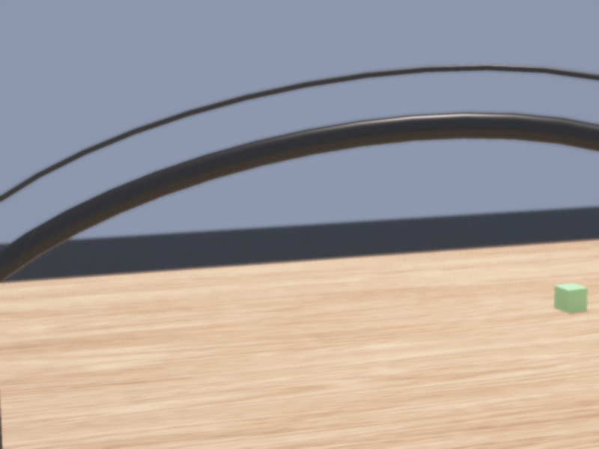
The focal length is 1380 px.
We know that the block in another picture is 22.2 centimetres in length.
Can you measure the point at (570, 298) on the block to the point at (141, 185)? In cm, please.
About 48.1 centimetres
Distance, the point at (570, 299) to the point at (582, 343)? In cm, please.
About 9 centimetres
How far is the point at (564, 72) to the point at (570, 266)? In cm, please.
About 56.8 centimetres
